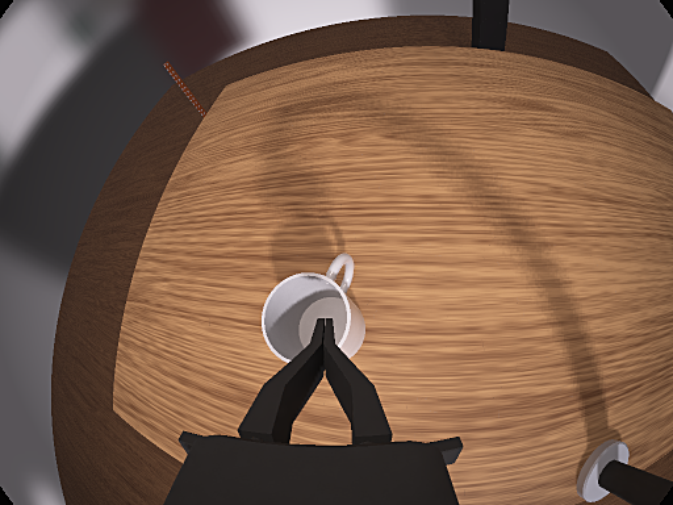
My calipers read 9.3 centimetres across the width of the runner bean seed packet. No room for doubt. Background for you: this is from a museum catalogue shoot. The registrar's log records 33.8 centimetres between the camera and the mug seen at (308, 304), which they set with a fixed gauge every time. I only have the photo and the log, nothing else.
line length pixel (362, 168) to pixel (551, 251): 33.9 centimetres
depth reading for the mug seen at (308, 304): 33.8 centimetres
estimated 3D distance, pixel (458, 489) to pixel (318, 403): 22.8 centimetres
